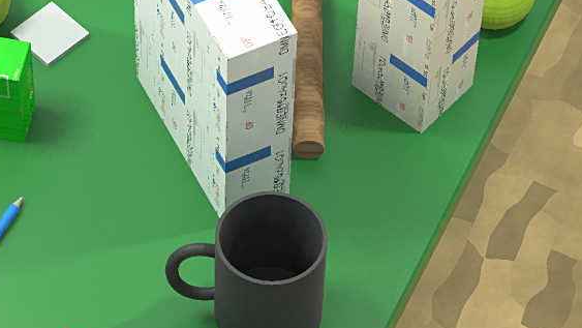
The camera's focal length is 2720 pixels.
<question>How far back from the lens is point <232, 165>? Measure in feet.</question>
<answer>7 feet.</answer>
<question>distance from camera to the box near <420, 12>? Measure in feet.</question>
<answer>Estimated at 7 feet.</answer>
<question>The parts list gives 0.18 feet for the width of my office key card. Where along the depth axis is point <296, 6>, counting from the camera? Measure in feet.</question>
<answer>Point <296, 6> sits about 7 feet away.</answer>
